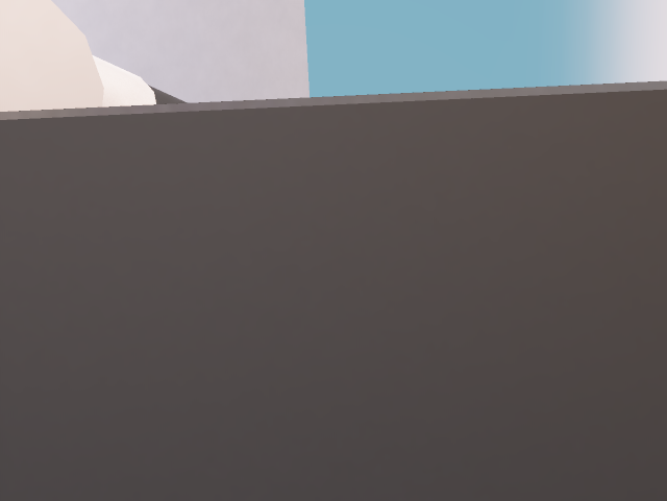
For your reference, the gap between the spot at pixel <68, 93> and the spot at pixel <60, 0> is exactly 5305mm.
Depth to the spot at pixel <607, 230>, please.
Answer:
Roughly 300mm
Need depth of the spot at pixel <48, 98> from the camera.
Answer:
Roughly 381mm
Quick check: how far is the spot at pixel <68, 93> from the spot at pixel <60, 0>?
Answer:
5305mm
